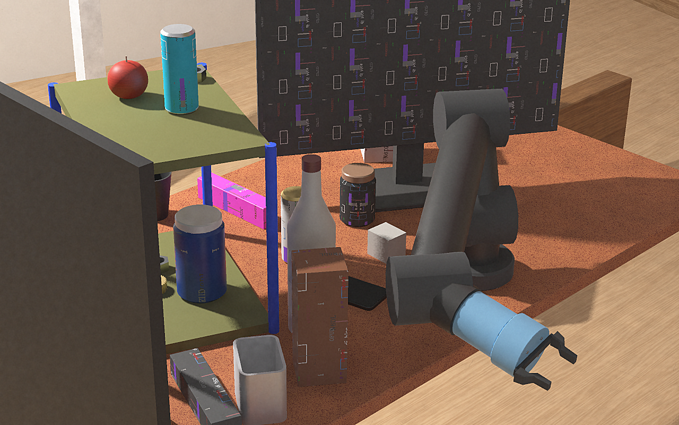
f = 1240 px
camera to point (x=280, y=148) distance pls The camera is 2.35 metres from point (x=280, y=148).
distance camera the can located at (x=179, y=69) That's 1.91 metres.
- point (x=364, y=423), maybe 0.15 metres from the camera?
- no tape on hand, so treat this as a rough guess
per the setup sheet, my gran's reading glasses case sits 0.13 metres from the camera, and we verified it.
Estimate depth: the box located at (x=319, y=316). Depth: 1.82 metres.
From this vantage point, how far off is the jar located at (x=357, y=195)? It's roughly 2.28 metres from the lens.
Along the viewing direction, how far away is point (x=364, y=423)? It's roughly 3.16 metres from the lens.
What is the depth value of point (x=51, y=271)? Maybe 1.6 metres.
